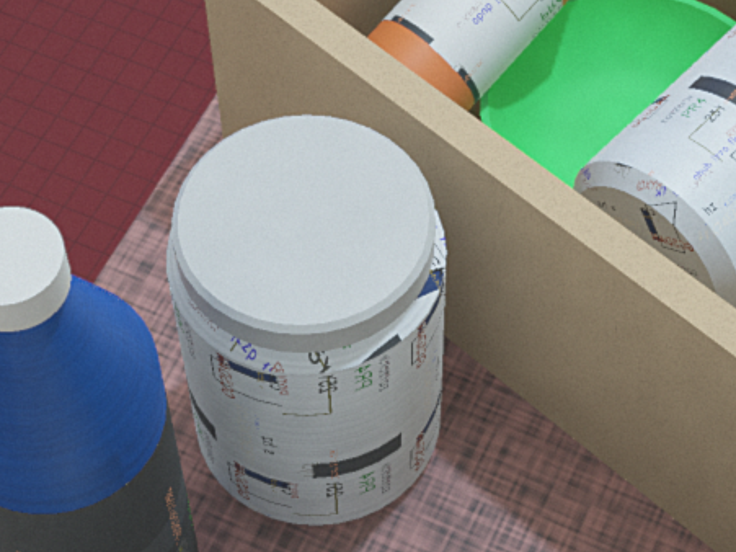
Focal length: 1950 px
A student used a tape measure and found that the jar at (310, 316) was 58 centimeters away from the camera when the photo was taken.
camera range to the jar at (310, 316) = 58 centimeters
